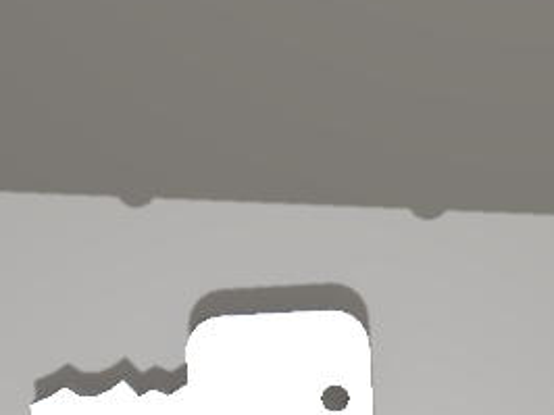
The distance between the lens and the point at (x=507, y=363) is 15.6 cm.
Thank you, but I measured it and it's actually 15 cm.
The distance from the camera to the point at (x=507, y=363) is 15 cm.
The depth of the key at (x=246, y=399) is 14.8 cm.
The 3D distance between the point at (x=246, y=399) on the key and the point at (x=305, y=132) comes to 3.7 cm.
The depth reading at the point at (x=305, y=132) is 14.5 cm.
